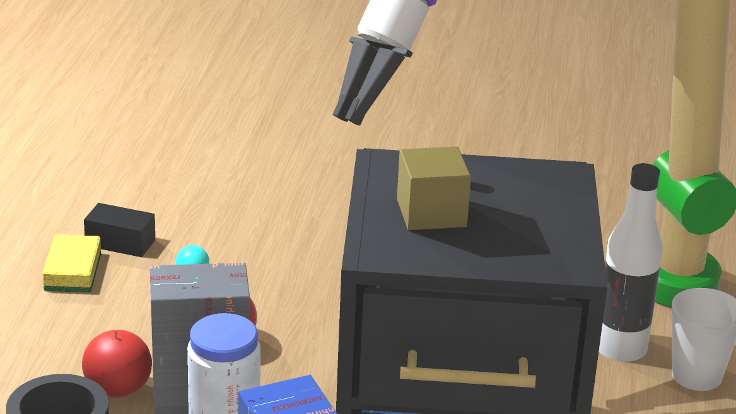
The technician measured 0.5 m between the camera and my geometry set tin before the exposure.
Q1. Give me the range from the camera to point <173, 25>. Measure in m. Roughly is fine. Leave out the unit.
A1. 2.6

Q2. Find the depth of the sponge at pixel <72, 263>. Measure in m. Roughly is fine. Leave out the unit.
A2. 2

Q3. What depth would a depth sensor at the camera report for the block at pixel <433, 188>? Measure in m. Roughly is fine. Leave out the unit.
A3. 1.6

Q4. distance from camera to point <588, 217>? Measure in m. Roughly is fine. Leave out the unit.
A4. 1.6

